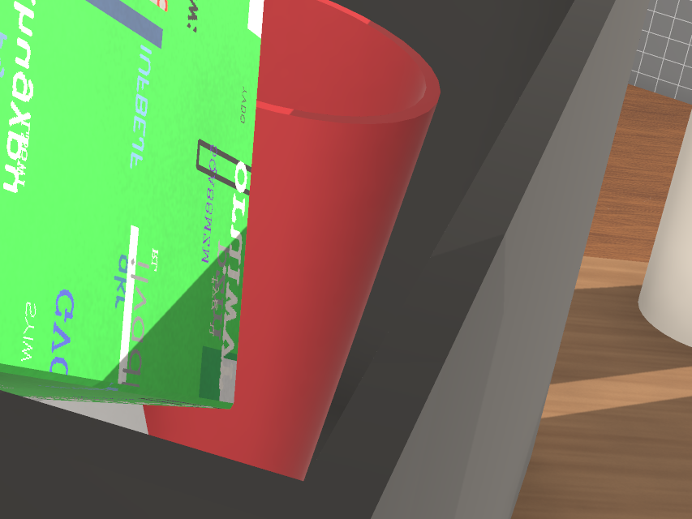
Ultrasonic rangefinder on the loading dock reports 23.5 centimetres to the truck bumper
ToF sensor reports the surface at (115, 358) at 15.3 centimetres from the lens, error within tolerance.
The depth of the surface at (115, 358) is 15.3 centimetres.
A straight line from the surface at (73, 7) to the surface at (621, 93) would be 25.4 centimetres long.
